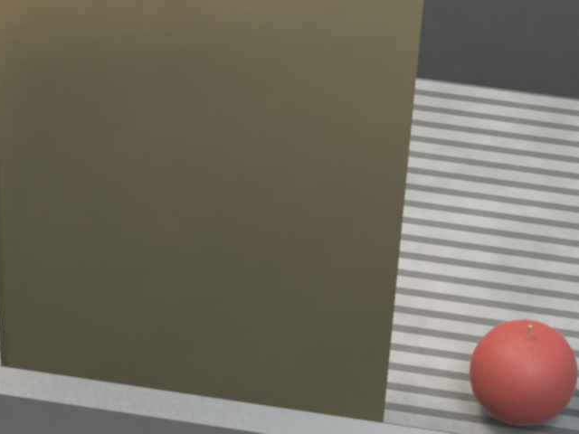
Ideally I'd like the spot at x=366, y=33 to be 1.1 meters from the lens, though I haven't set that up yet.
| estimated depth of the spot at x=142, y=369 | 1.5 meters |
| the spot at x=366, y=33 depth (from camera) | 1.4 meters |
